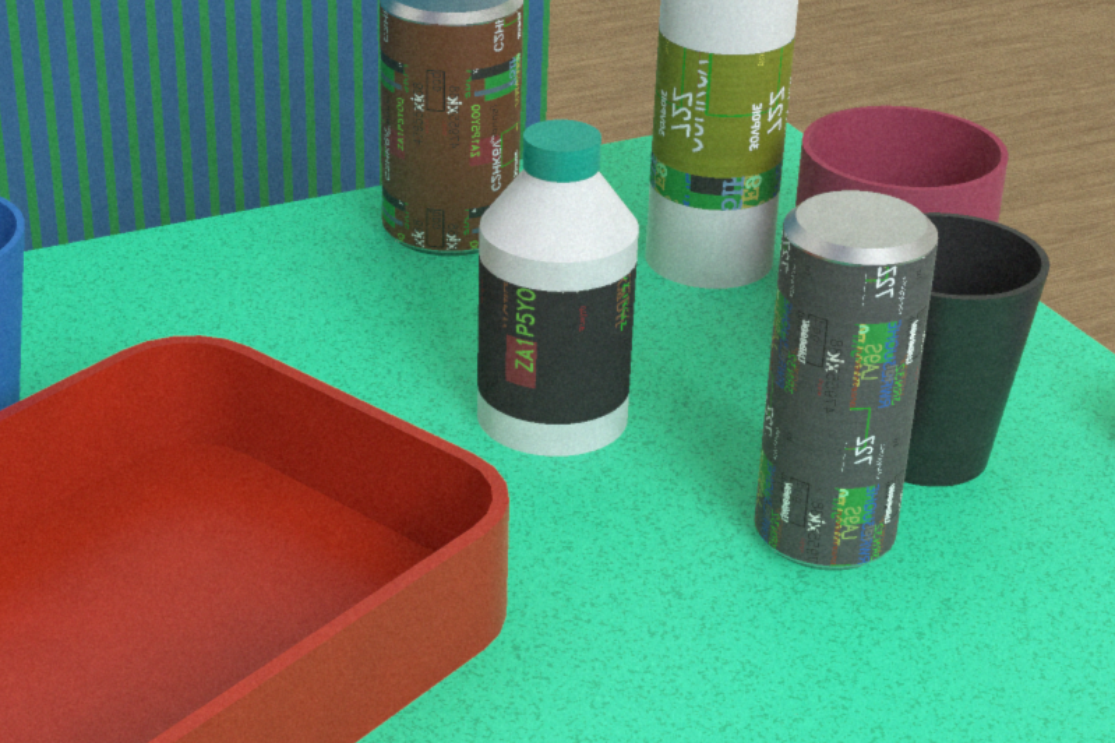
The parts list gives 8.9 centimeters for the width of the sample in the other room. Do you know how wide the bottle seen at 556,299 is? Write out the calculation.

Distance ~ 81.5 cm
Opposite edges: (479, 284), (633, 291)
Apparent span = sqrt((633 - 479)**2 + (291 - 284)**2) = 154 px
Focal length ~ 2080 px
Real span = distance * apparent span / focal length = 81.5 * 154 / 2080 = 6.0 cm
